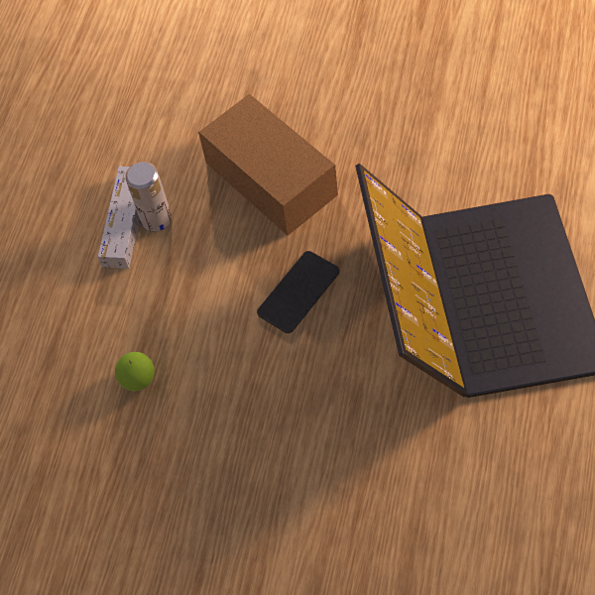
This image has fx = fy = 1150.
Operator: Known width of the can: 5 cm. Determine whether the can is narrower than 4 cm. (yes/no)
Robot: no
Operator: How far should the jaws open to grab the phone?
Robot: 7 cm
